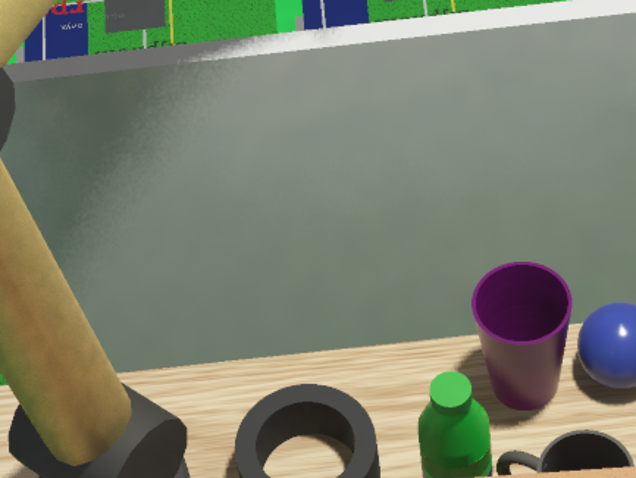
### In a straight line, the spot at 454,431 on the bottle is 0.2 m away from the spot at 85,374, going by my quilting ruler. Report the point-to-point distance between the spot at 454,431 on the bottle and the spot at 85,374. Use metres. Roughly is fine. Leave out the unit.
0.2

